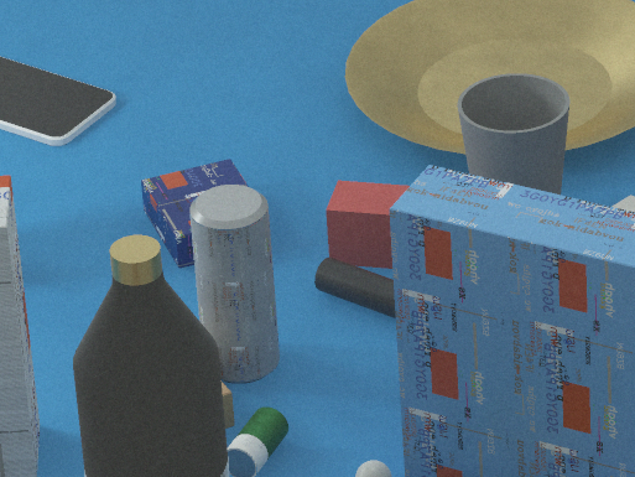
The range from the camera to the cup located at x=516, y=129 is 3.07 meters.
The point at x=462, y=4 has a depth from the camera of 3.32 meters.
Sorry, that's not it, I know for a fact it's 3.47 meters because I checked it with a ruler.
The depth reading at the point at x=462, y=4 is 3.47 meters.
